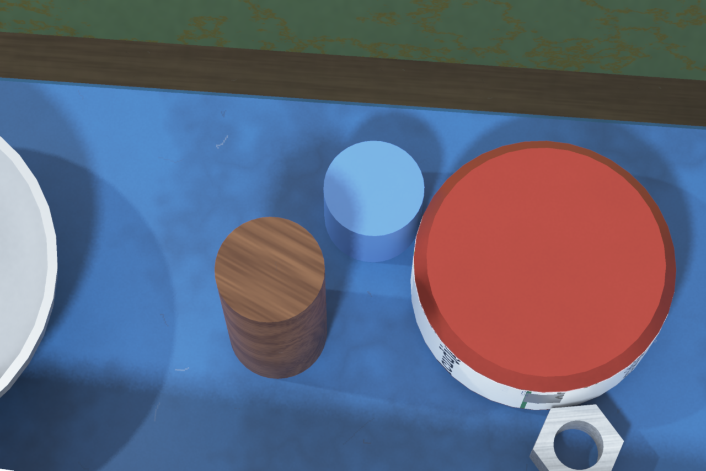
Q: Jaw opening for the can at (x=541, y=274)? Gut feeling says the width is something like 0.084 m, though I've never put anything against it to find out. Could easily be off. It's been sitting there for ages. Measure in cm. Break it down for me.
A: Distance from the camera ≈ 58.7 cm
Edge pixels: (413, 258), (673, 293)
Apparent size = √((673 − 413)² + (293 − 258)²) = 262 px
Focal length ≈ 1820 px
True size = distance from the camera × apparent size / focal length = 58.7 × 262 / 1820 = 8.5 cm
